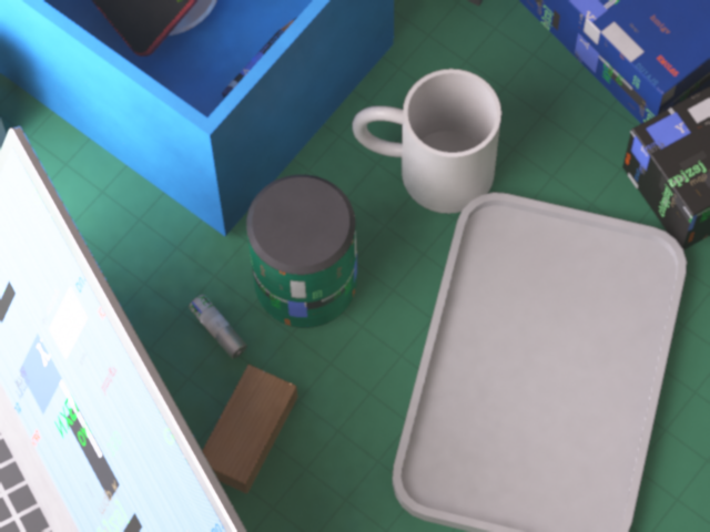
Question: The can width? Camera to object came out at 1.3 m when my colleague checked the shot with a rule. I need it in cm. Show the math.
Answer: Distance from the camera ≈ 130.0 cm (your figure)
Opposite edges: (249, 252), (355, 249)
Apparent span = √((355 − 249)² + (252 − 249)²) = 106 px
Focal length ≈ 2250 px
True span = distance from the camera × apparent span / focal length = 130.0 × 106 / 2250 = 6.1 cm
